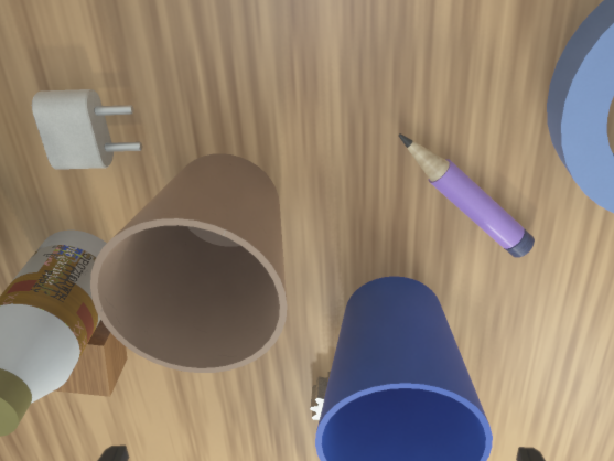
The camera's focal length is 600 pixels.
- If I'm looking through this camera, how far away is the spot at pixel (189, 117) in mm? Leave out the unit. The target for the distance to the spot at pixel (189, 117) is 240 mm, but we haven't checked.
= 299
